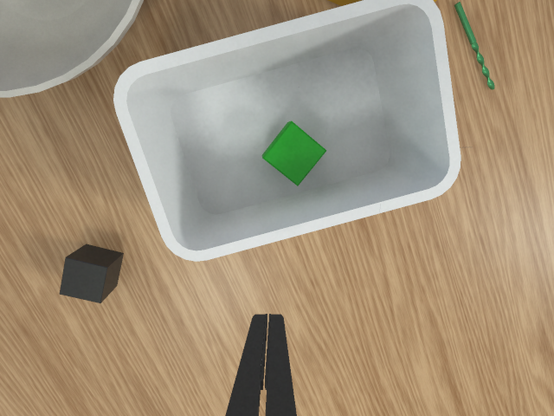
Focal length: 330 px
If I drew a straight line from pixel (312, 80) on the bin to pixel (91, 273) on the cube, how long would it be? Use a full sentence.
The straight-line distance between pixel (312, 80) on the bin and pixel (91, 273) on the cube is 18.3 cm.
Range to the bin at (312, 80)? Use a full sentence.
The range from the camera to the bin at (312, 80) is 20.6 cm.
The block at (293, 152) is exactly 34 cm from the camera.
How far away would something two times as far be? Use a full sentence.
That comes to 68 cm.
